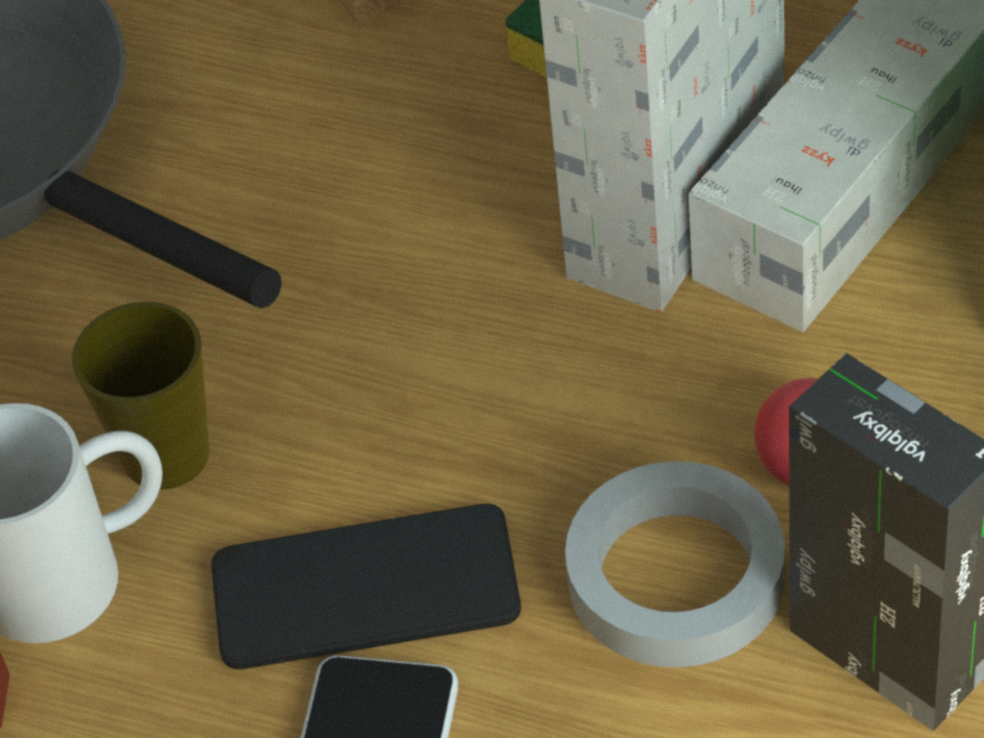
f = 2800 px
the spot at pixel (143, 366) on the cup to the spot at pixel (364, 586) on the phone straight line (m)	0.17
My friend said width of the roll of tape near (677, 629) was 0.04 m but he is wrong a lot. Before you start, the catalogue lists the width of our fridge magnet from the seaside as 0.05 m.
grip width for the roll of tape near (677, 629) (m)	0.11
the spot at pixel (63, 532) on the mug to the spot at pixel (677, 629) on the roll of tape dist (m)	0.3
